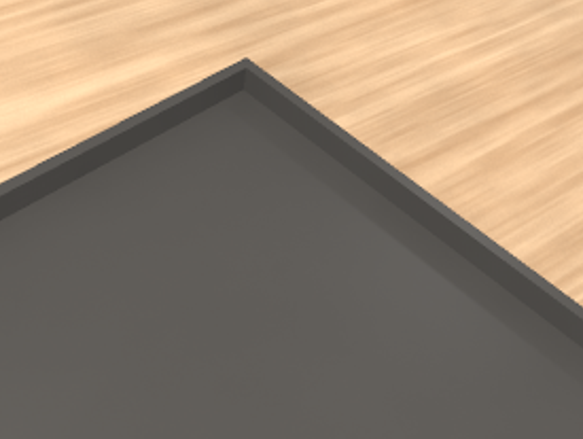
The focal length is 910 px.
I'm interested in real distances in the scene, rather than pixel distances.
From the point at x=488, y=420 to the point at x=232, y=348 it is 6.5 cm.
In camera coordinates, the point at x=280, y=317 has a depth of 23.2 cm.
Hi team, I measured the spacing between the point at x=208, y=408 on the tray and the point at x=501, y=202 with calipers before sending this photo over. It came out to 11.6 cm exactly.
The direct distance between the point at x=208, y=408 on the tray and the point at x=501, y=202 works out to 11.6 cm.
